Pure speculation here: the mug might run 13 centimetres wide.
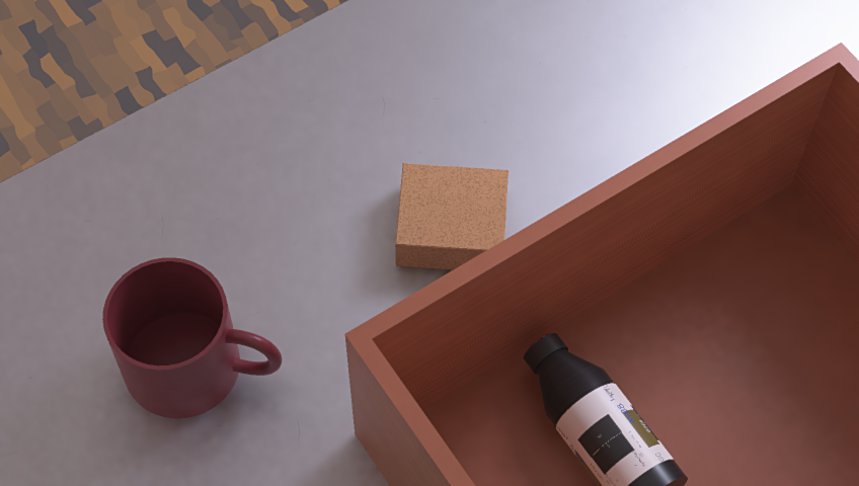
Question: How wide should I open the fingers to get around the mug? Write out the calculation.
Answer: Distance ≈ 113.4 cm
Endpoints: (120, 368), (227, 306)
Apparent size = sqrt((227 - 120)^2 + (368 - 306)^2) = 124 px
Focal length ≈ 1640 px
Actual size = distance * apparent size / focal length = 113.4 * 124 / 1640 = 8.6 cm
